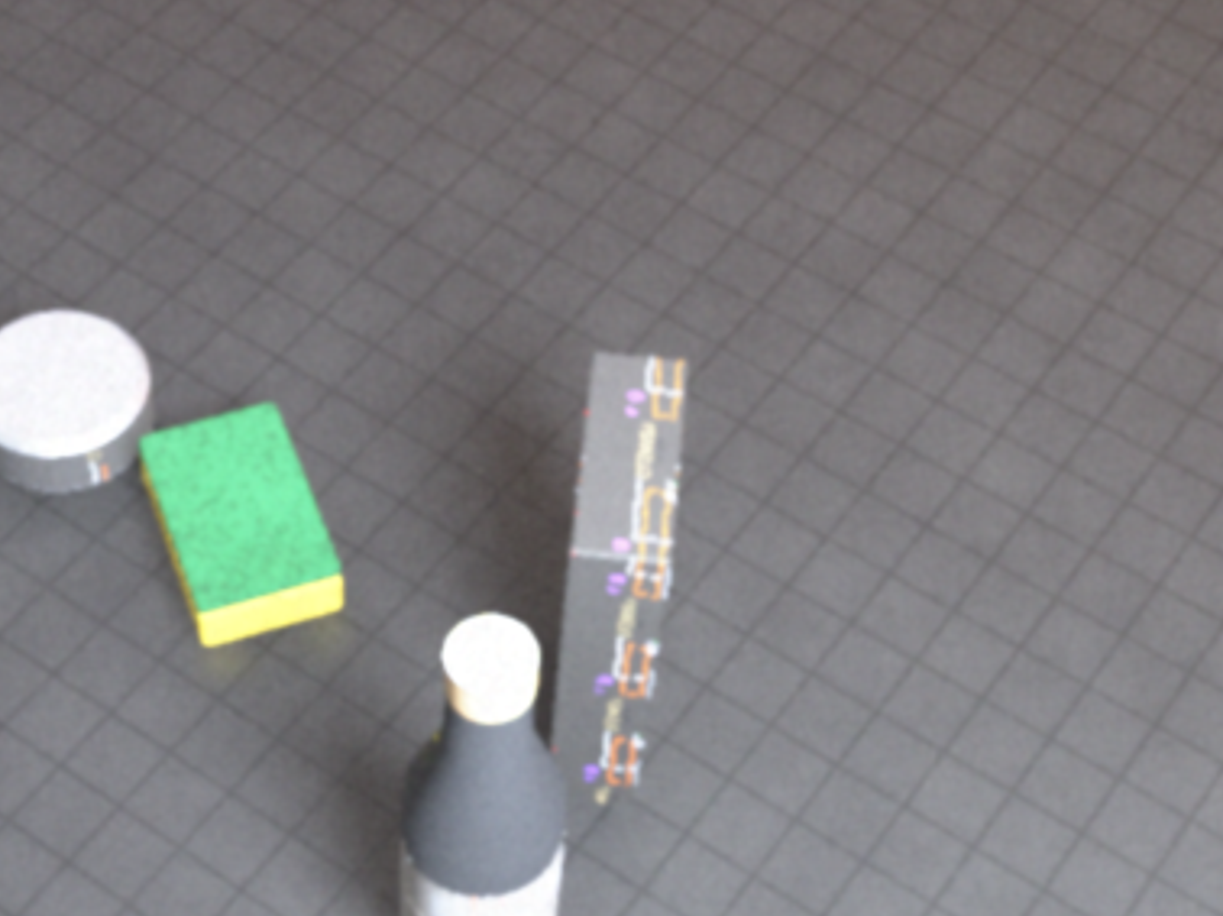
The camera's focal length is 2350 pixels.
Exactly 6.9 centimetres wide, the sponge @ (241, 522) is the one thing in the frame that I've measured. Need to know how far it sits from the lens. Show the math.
Real size = 6.9 cm (as stated)
Edges: (168, 547), (308, 497)
Size in the image = √((308 − 168)² + (547 − 497)²) = 149 px
Distance = focal length × real size ÷ size in the image = 2350 × 6.9 ÷ 149 = 108.8 cm
